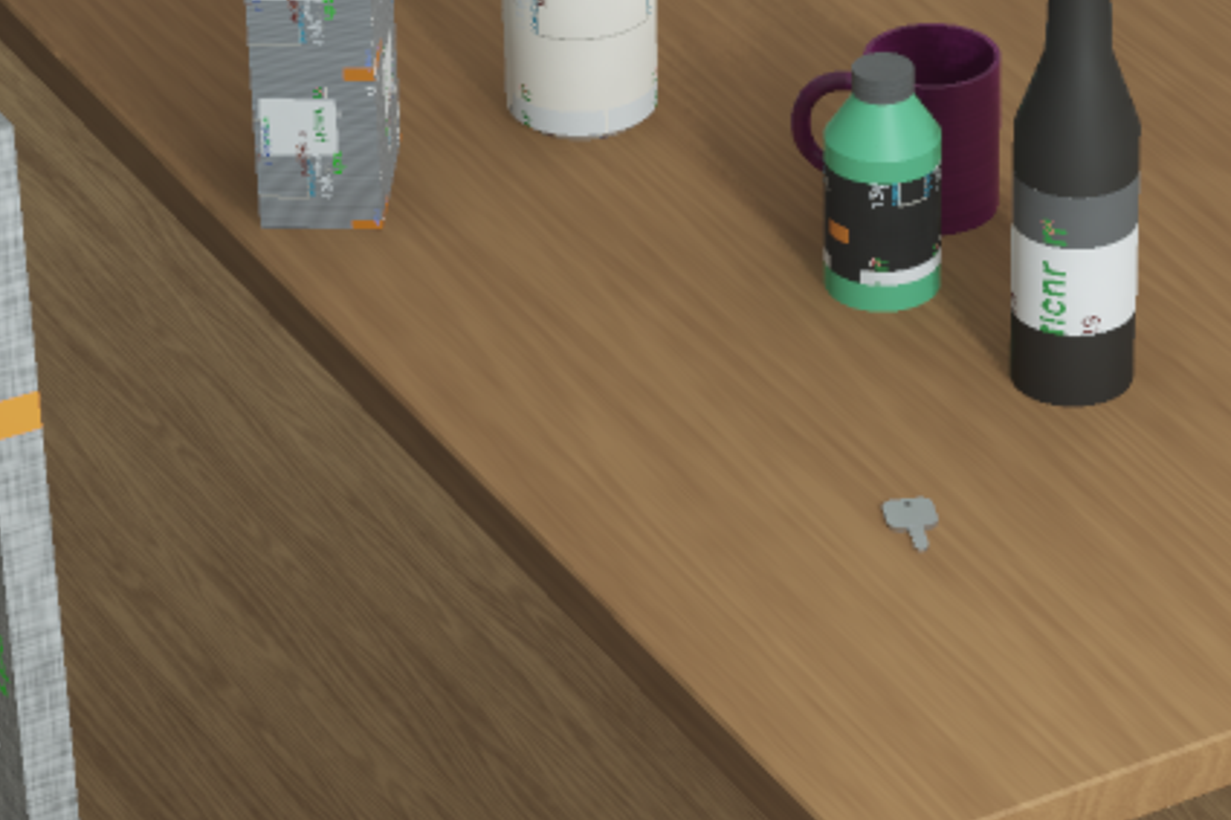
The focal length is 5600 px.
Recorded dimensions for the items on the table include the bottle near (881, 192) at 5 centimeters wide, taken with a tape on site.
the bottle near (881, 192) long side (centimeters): 11
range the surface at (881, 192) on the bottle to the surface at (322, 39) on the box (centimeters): 26
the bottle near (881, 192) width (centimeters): 5
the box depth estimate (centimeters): 245
